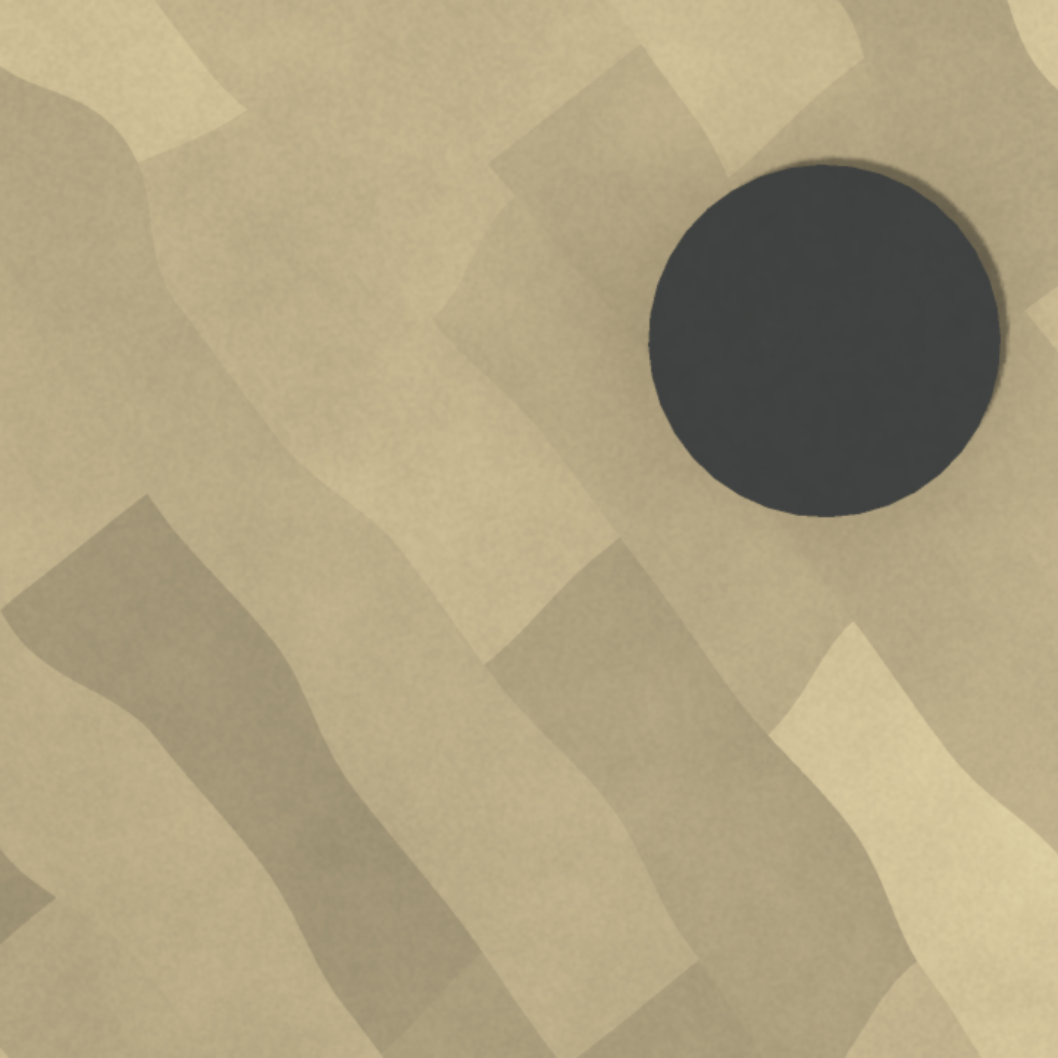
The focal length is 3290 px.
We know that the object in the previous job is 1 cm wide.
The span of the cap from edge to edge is 4 cm.
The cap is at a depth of 36 cm.
